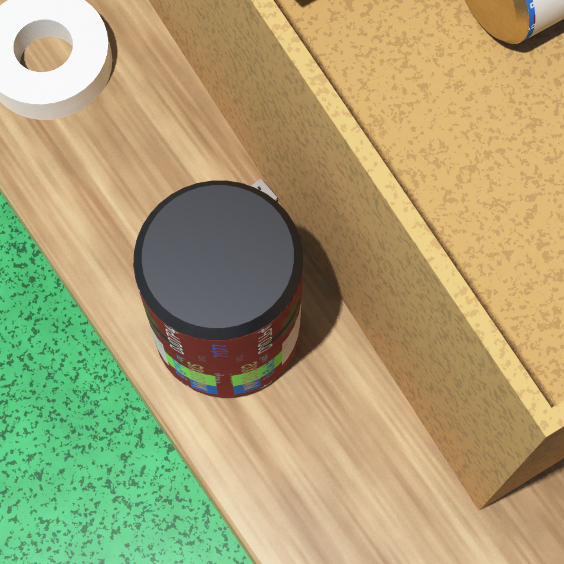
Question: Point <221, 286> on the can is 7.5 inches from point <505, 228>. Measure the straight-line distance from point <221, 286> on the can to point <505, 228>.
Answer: The answer is 7.5 inches.

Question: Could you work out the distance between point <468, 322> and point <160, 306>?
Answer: Straight line: 5.4 inches.

